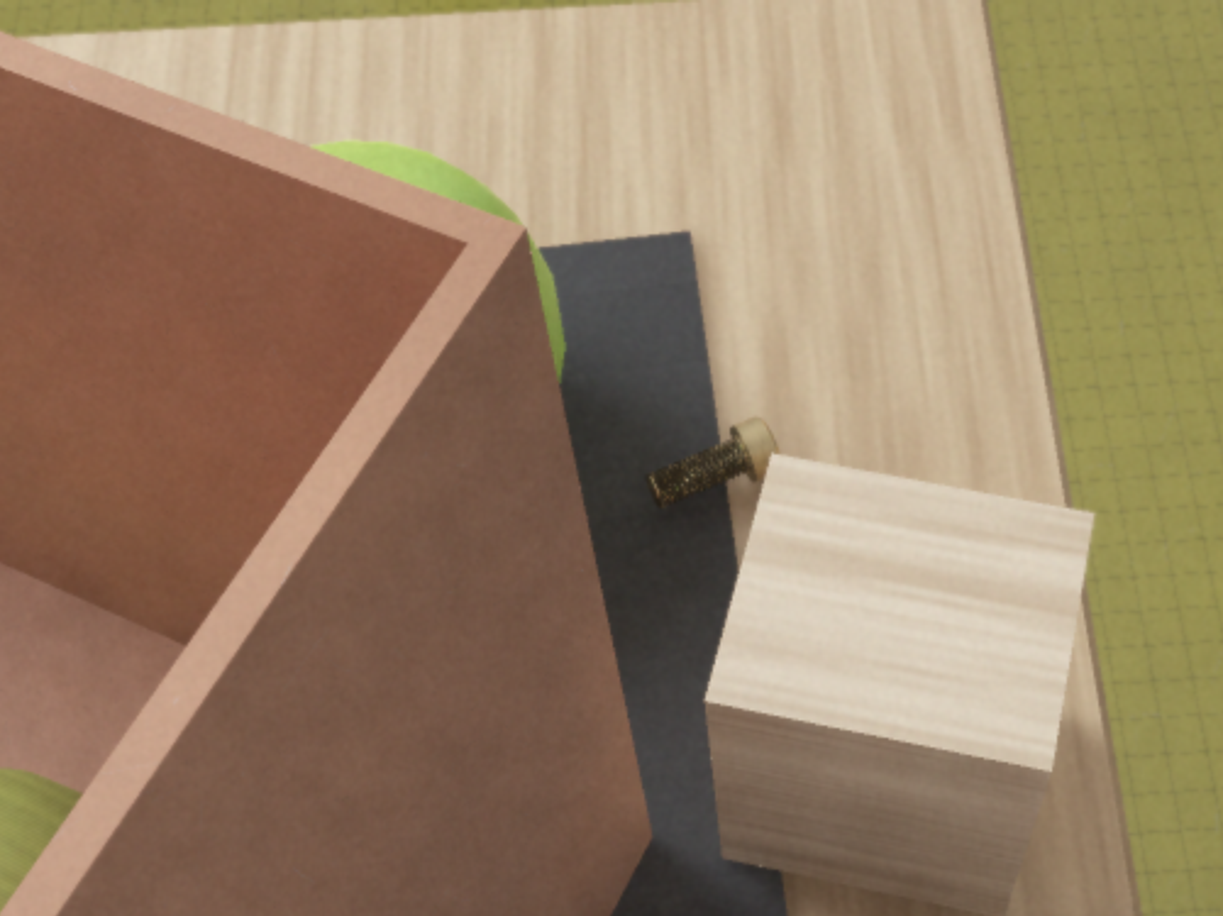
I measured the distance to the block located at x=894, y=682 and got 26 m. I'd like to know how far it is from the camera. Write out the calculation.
26 m can't be right, so I'll go by the picture.
Physical size ≈ 5.1 cm
Edge pixels: (719, 654), (1060, 717)
Size in the image = √((1060 − 719)² + (717 − 654)²) = 347 px
Focal length ≈ 1760 px
Depth = focal length × physical size ÷ size in the image = 1760 × 5.1 ÷ 347 = 25.9 cm
